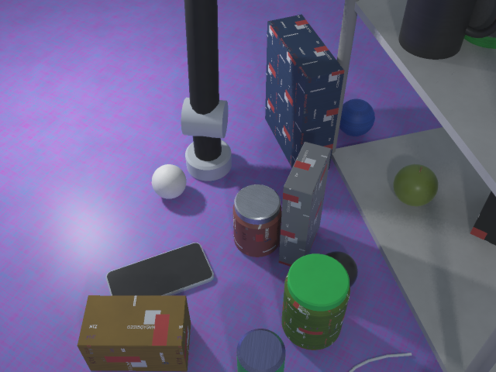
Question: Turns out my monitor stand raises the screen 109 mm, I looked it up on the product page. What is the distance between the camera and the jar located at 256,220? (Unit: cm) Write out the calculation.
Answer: Real span ≈ 6.7 cm
Edges: (233, 220), (280, 220)
Span in the image = 280 - 233 = 47 px
Focal length ≈ 550 px
Distance = focal length × real span / span in the image = 550 × 6.7 / 47 = 78.4 cm
